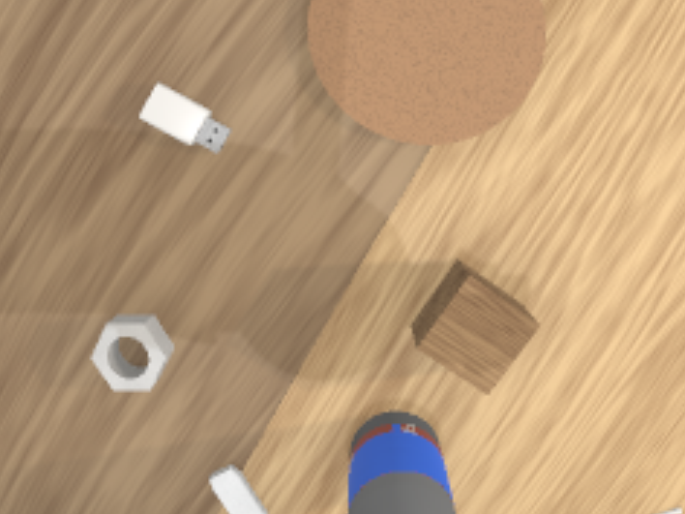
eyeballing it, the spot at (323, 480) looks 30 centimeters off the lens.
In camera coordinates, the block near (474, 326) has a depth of 29 centimeters.
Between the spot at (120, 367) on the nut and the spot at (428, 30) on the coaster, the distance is 21 centimeters.
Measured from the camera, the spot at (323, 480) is 34 centimeters away.
